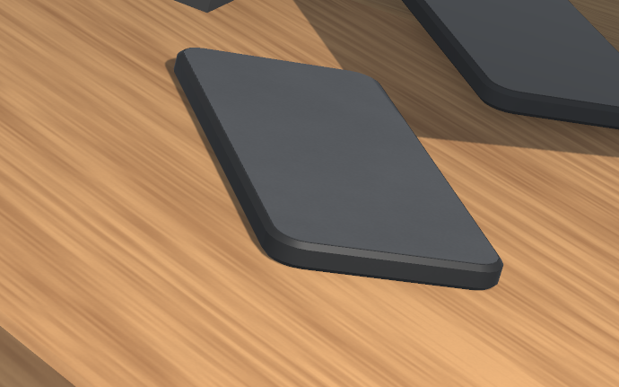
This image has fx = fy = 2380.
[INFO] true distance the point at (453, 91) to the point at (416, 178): 115 mm
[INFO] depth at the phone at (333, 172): 696 mm
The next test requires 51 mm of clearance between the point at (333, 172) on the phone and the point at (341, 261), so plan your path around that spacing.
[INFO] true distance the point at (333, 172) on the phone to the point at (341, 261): 55 mm
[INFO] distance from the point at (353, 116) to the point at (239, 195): 80 mm
